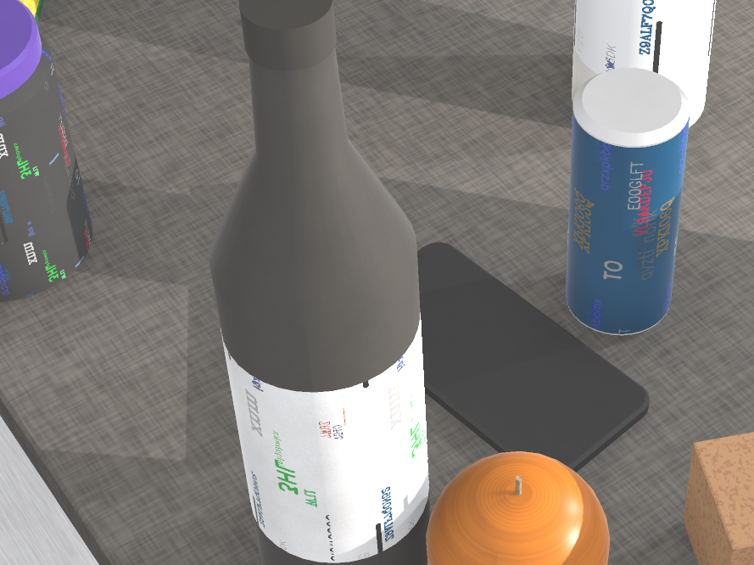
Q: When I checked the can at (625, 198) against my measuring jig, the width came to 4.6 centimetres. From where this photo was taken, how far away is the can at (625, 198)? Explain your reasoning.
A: True span ≈ 4.6 cm (as stated)
Endpoints: (569, 199), (680, 203)
Span in the image = sqrt((680 - 569)^2 + (203 - 199)^2) = 111 px
Focal length ≈ 1740 px
Depth = focal length * true span / span in the image = 1740 * 4.6 / 111 = 72.1 cm
